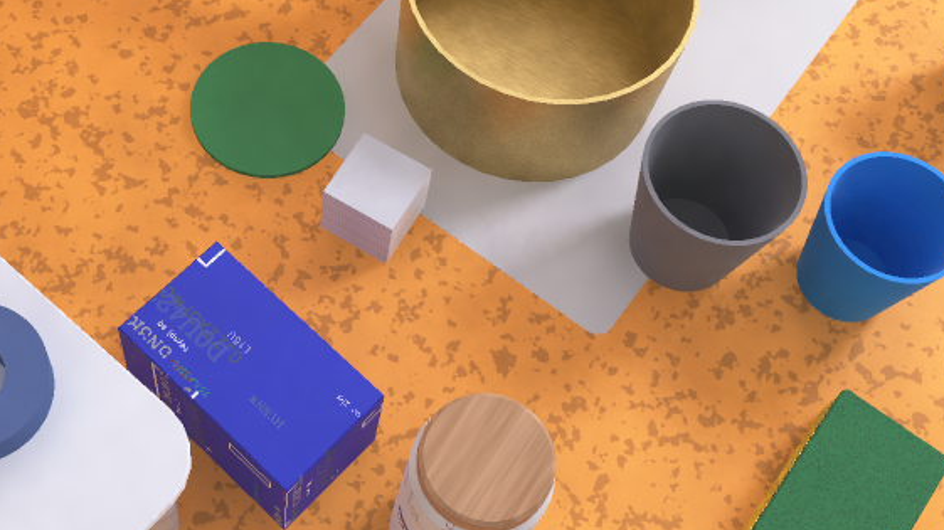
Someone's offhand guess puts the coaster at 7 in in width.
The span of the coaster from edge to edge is 4 in.
